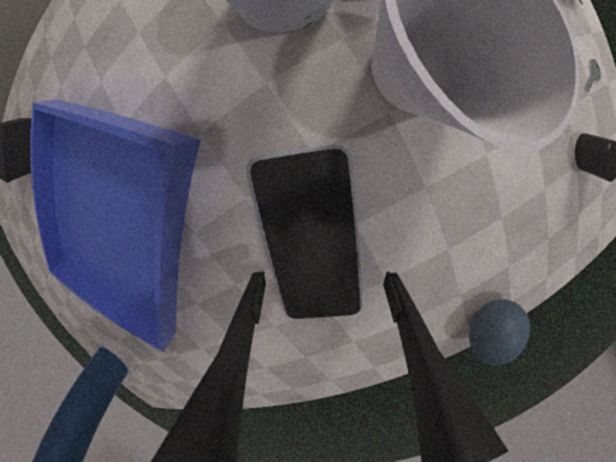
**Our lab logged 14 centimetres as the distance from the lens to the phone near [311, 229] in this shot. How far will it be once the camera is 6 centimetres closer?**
That would be 8 centimetres.

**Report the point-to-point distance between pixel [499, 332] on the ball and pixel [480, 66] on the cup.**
A string stretched from pixel [499, 332] on the ball to pixel [480, 66] on the cup would measure 16.5 centimetres.

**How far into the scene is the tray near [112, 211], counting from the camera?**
The camera is separated from the tray near [112, 211] by 15.2 centimetres.

